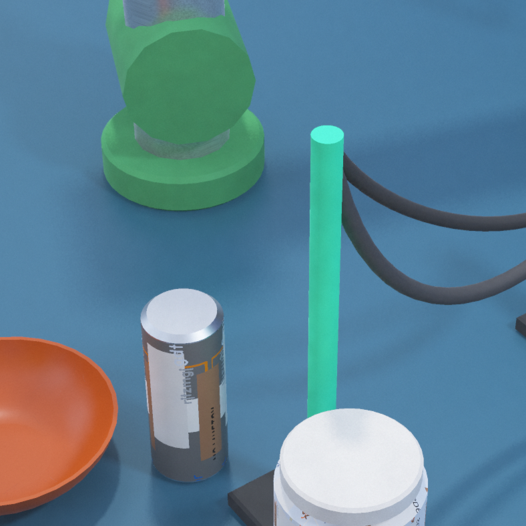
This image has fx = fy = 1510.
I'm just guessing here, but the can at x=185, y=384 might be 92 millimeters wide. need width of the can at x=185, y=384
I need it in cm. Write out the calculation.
Depth ≈ 98.4 cm
Endpoints: (146, 388), (225, 382)
Span in pixels = √((225 − 146)² + (388 − 382)²) = 79 px
True span = depth × span in pixels ÷ focal length = 98.4 × 79 ÷ 1510 = 5.1 cm
